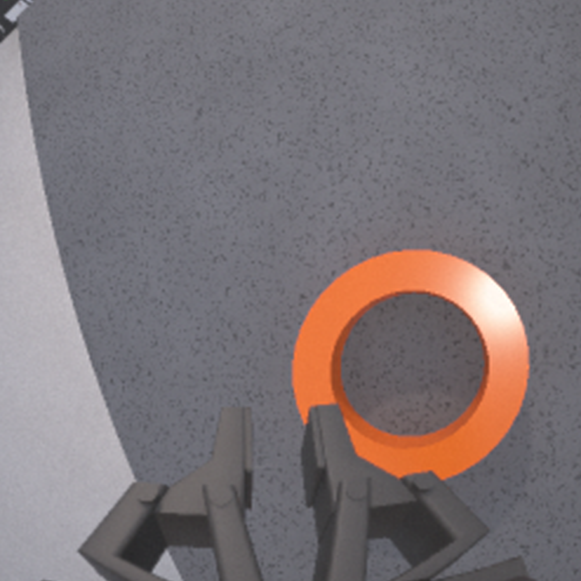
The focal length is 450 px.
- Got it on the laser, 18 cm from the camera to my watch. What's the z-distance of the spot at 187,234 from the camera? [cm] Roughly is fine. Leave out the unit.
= 28
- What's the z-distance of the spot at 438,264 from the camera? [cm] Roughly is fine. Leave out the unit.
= 20
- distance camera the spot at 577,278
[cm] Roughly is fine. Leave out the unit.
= 20
